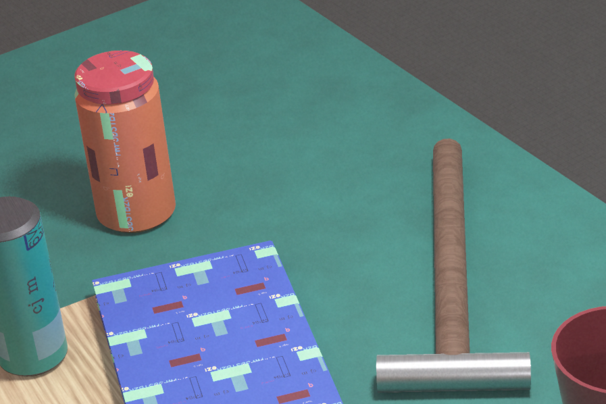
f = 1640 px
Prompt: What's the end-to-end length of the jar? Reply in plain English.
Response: The span of the jar along its longest direction is 0.15 meters.

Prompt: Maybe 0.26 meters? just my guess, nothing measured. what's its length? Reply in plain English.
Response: Along its longest axis, the jar measures 0.15 meters.

